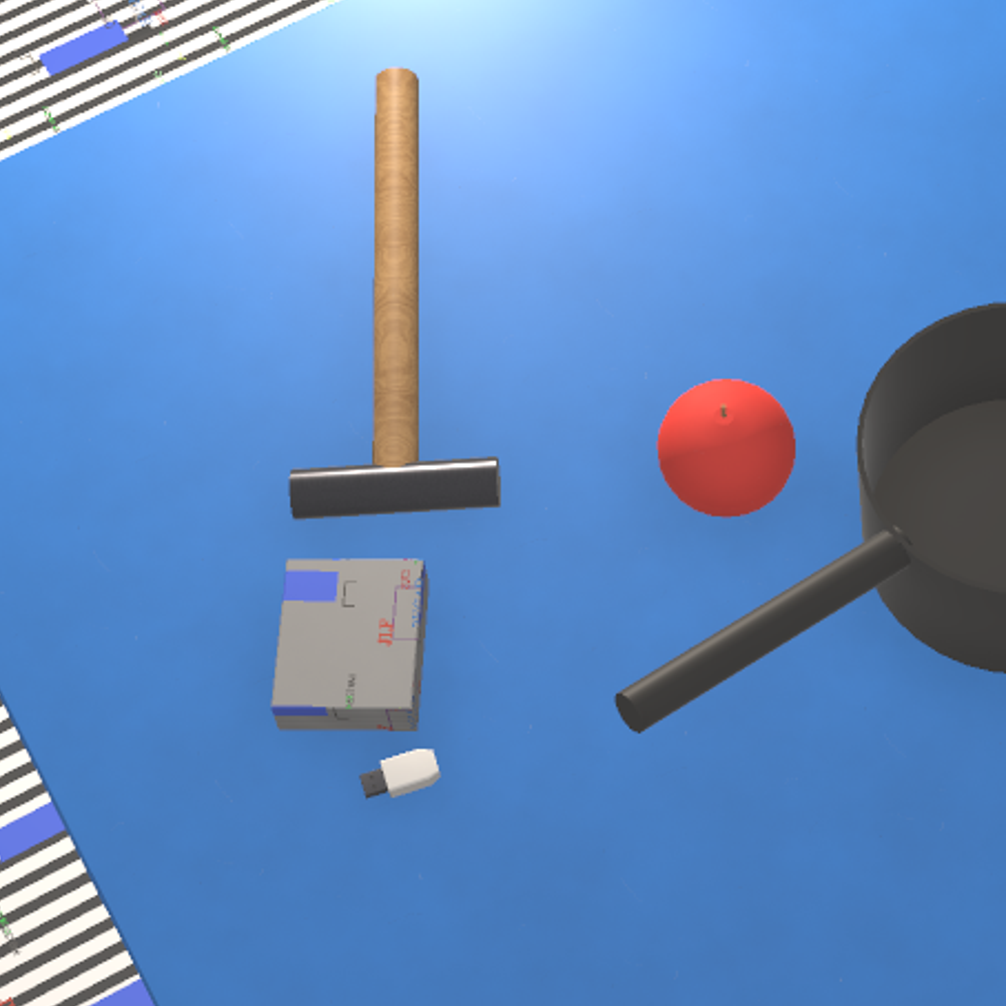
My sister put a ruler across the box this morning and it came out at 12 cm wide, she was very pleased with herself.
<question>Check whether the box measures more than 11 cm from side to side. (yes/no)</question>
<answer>Yes</answer>
